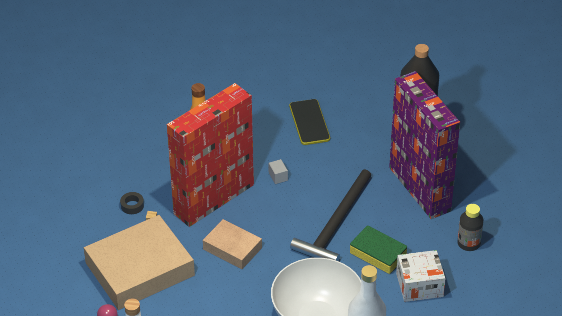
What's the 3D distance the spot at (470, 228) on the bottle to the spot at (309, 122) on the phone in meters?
0.54 meters
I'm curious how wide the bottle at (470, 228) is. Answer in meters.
0.05 meters
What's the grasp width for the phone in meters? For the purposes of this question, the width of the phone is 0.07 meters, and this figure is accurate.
0.07 meters
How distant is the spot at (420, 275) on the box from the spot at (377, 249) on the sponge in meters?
0.14 meters
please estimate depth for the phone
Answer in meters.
3.73 meters
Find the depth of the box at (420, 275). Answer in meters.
3.31 meters
